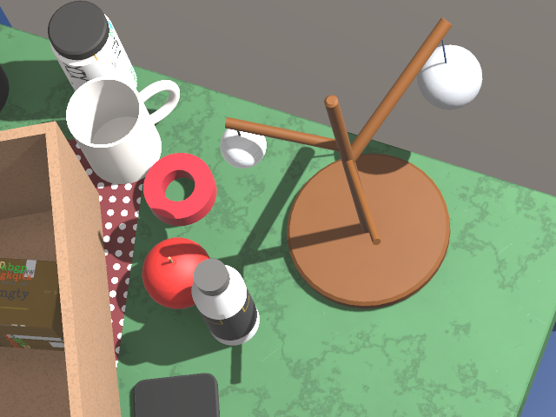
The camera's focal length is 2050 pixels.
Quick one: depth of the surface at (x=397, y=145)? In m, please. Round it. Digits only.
2.4
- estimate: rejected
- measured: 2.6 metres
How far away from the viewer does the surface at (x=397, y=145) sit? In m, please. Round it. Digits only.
2.6
